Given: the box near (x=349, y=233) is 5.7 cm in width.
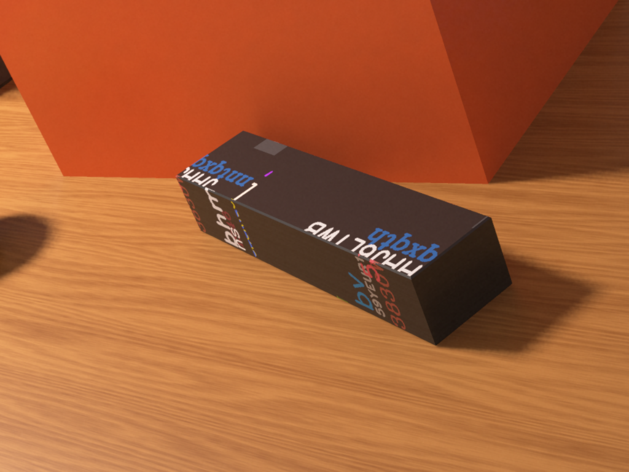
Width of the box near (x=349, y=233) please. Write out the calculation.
Actual size ≈ 5.7 cm (as stated)
So the width is 5.7 cm.
